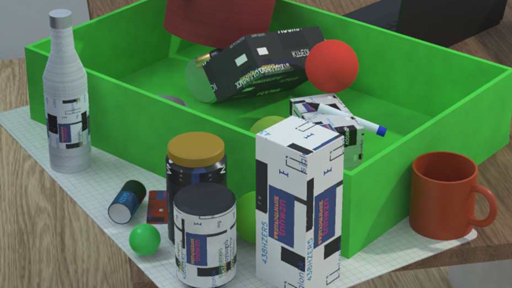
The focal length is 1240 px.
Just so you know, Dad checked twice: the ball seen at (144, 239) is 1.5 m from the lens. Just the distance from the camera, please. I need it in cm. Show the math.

Depth = 150.0 cm (as stated)
So the depth is 150.0 cm.
